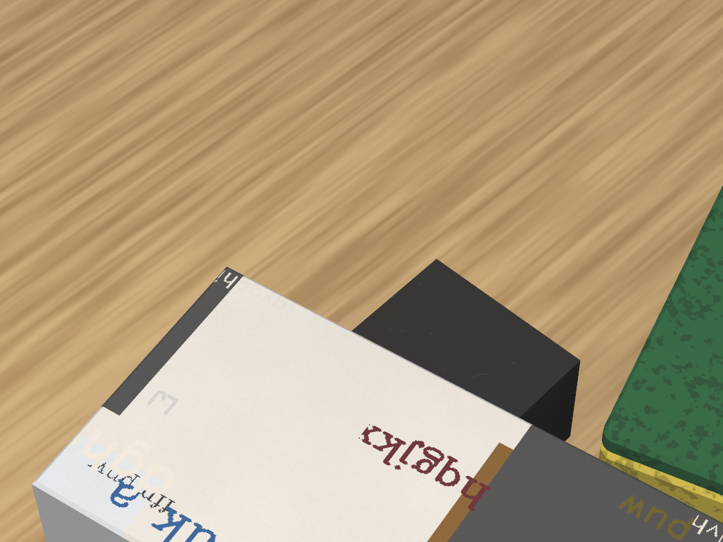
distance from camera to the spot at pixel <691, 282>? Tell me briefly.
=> About 46.4 centimetres from the camera.
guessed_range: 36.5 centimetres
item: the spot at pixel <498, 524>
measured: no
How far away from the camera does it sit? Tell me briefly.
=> It's 37.9 centimetres away.
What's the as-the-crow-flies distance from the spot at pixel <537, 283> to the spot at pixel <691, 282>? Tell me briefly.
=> They're about 5.8 centimetres apart.
